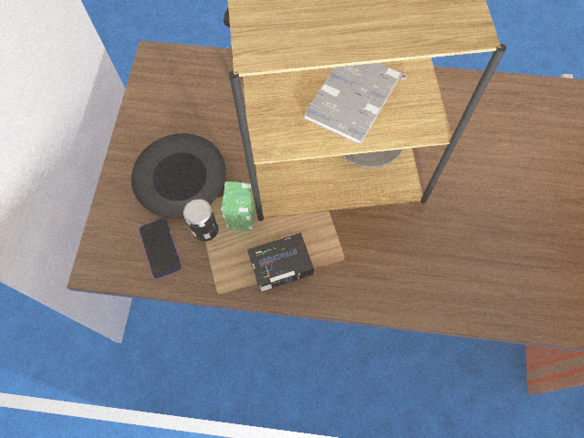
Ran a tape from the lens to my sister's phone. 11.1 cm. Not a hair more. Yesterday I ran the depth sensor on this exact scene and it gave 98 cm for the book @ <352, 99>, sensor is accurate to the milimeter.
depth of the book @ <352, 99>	98 cm
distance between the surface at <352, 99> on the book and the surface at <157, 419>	63.4 cm
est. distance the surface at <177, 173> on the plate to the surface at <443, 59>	148.6 cm
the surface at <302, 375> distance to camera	175.6 cm
